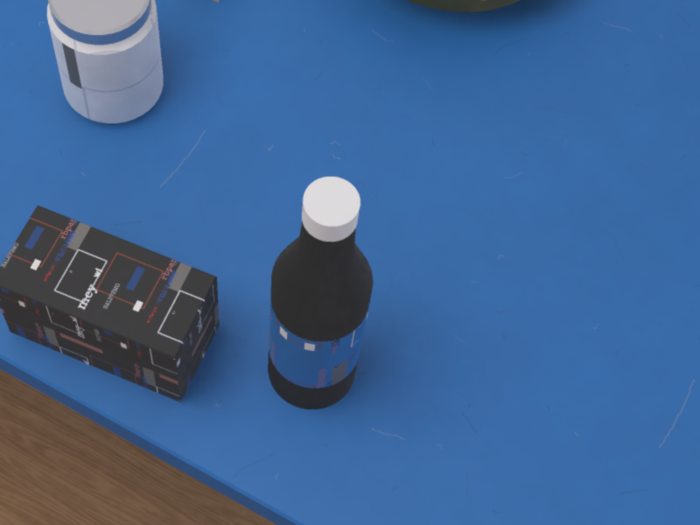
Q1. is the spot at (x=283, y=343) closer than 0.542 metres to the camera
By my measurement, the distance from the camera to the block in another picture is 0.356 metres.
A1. no

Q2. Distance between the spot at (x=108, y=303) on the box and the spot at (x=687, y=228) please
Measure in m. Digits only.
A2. 0.429

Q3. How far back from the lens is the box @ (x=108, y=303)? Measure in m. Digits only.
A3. 0.799

